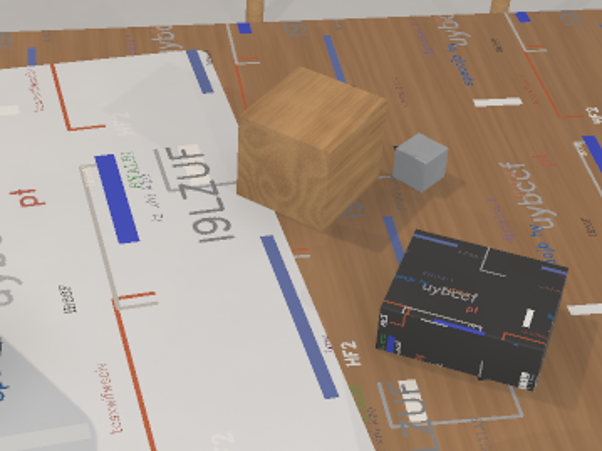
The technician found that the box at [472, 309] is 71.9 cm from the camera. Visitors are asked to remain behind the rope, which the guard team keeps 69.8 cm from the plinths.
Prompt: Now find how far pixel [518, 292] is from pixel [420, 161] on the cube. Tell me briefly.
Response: Straight line: 13.2 cm.

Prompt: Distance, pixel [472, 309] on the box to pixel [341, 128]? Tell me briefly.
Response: 13.9 cm

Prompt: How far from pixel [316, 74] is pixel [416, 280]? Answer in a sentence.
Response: It comes to 16.4 cm.

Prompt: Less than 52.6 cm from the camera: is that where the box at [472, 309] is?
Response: no

